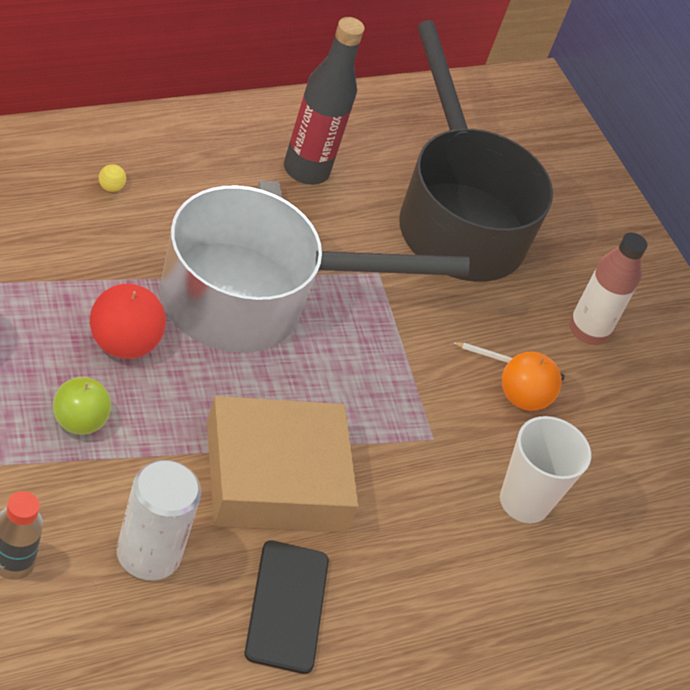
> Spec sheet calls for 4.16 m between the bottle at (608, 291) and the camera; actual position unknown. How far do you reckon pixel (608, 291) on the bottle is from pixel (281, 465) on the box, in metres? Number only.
0.47
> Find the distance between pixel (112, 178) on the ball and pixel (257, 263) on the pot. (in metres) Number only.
0.2
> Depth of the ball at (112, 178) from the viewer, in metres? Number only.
2.1
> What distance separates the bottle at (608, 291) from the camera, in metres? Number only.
2.08
